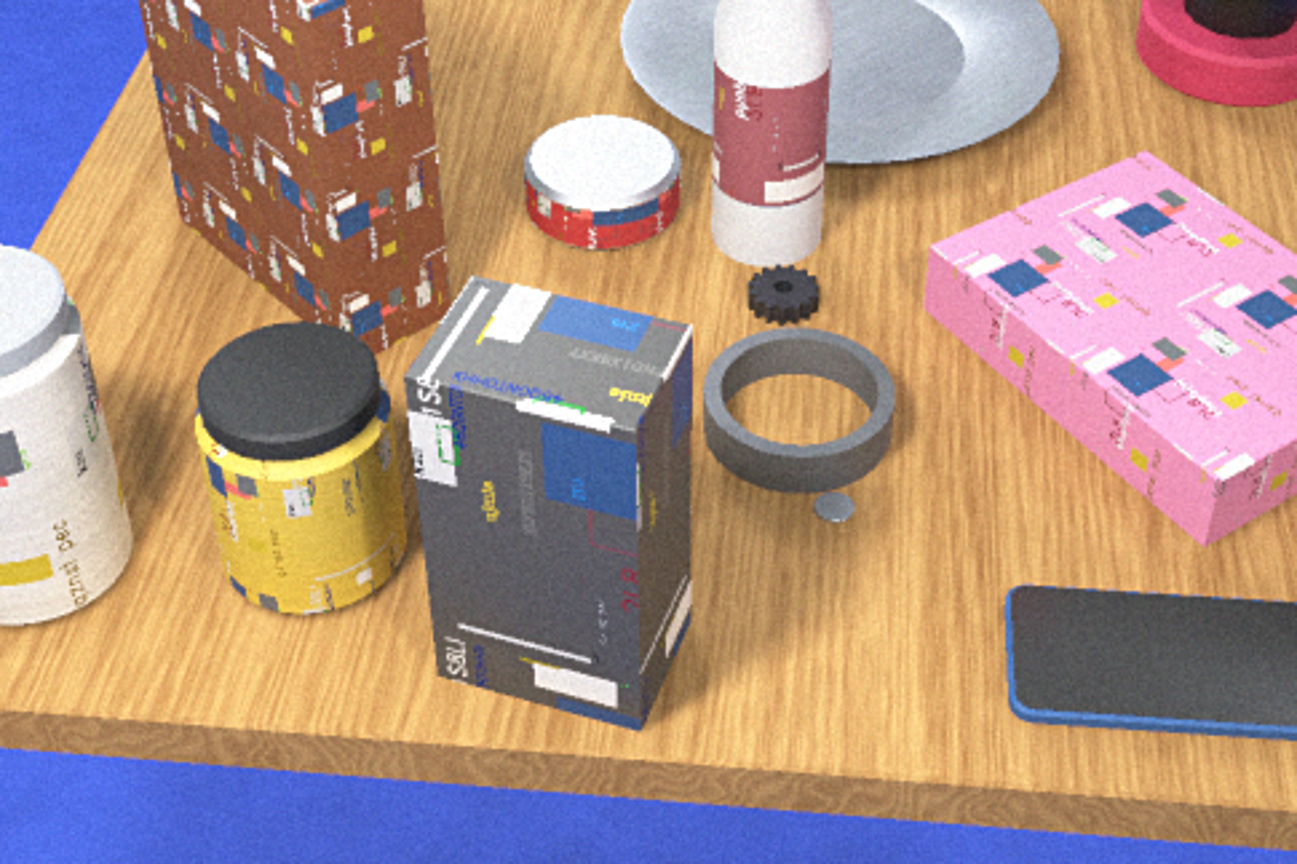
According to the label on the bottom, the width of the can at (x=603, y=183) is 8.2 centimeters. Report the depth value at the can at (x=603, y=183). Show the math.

Real span = 8.2 cm, as given
Edge pixels: (525, 184), (677, 184)
Apparent span = 677 - 525 = 152 px
Focal length ~ 2010 px
Depth = focal length * real span / apparent span = 2010 * 8.2 / 152 = 108.4 cm
